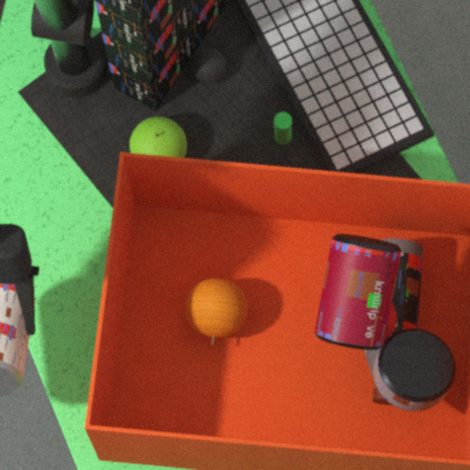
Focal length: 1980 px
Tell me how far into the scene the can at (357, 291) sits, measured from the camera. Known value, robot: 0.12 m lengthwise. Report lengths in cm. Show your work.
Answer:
True size = 12.0 cm (your figure)
Endpoints: (347, 347), (368, 237)
Size in pixels = sqrt((368 - 347)^2 + (347 - 237)^2) = 112 px
Distance from the camera = focal length * true size / size in pixels = 1980 * 12.0 / 112 = 212.1 cm
